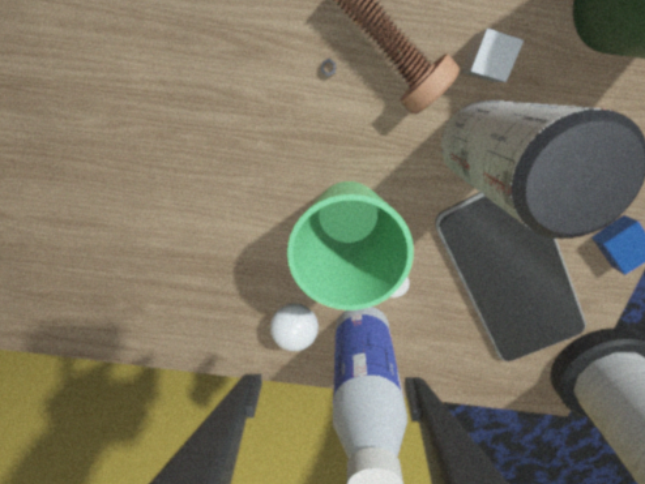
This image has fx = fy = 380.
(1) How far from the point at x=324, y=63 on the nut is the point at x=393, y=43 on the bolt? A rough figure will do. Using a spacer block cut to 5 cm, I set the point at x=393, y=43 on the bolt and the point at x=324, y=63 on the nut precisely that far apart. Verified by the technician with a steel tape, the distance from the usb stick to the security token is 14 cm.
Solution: Straight line: 5 cm.
